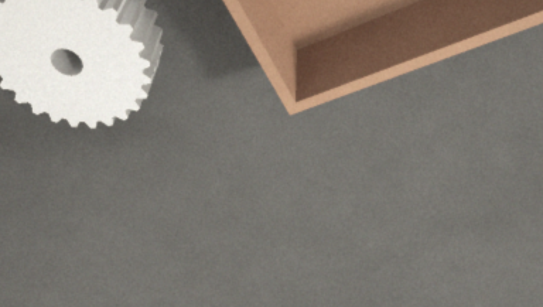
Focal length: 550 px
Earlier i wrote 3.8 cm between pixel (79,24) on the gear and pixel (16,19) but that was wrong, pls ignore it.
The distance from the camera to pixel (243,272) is 28.5 cm.
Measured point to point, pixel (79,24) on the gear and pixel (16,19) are 1.9 cm apart.
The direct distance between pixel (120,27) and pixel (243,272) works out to 15.5 cm.
